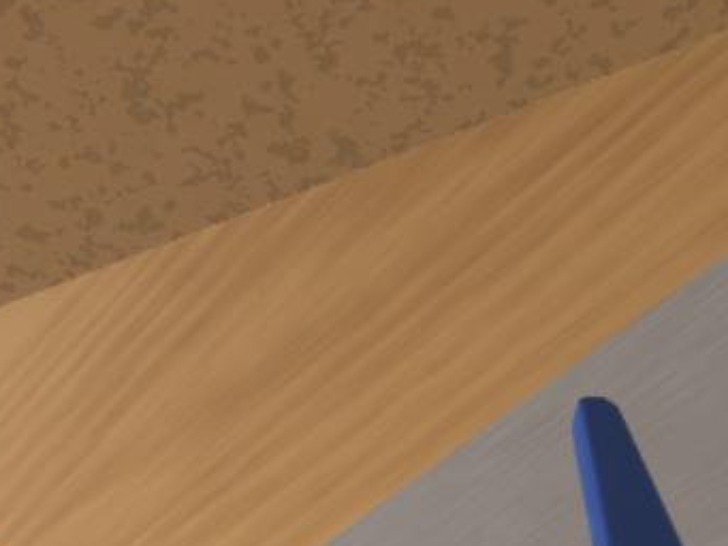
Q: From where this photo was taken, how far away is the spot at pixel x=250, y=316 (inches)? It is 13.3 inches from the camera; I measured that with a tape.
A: 13.3 inches
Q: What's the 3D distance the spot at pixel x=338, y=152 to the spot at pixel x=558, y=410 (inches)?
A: ~6.8 inches
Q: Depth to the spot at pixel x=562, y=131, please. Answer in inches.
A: ~11.4 inches
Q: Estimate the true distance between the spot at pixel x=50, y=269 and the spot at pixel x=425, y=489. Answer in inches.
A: ~7.6 inches
